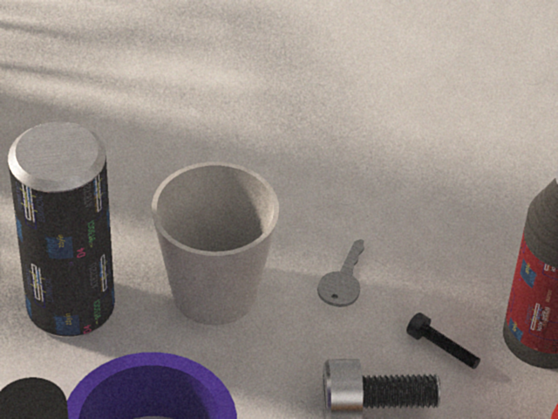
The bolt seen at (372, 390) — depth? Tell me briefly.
Approximately 935 millimetres.
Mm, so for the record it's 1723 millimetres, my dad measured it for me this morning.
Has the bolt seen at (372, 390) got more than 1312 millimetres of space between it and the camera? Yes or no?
yes
